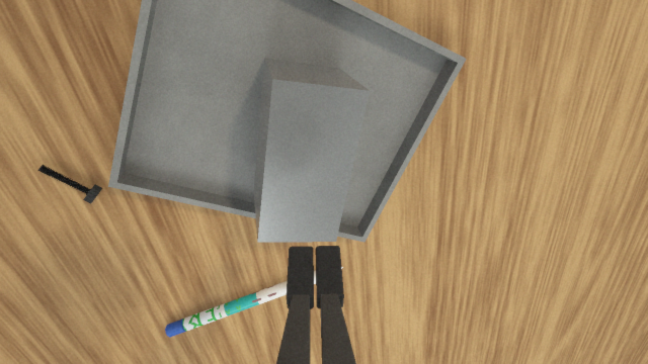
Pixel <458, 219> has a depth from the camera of 0.249 m.
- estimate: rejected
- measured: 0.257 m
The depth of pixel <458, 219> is 0.257 m.
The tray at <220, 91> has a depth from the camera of 0.173 m.
